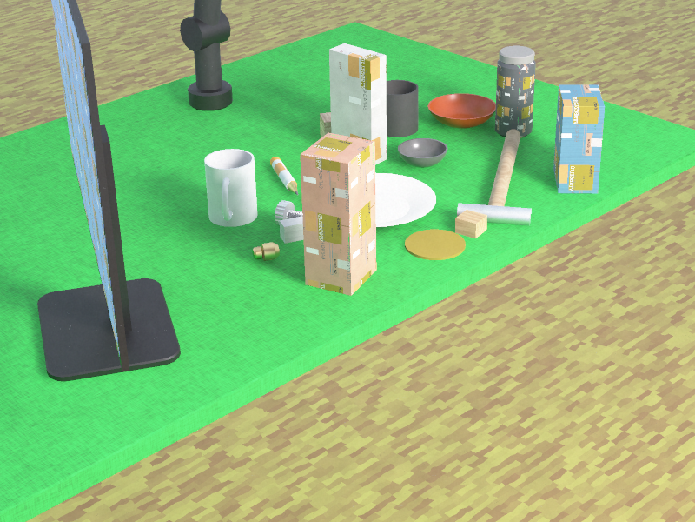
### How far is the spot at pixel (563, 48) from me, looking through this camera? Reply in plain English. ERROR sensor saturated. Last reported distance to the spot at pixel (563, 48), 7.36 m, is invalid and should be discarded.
The camera is separated from the spot at pixel (563, 48) by 5.35 m.

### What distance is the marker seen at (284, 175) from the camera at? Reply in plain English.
The camera is separated from the marker seen at (284, 175) by 2.11 m.

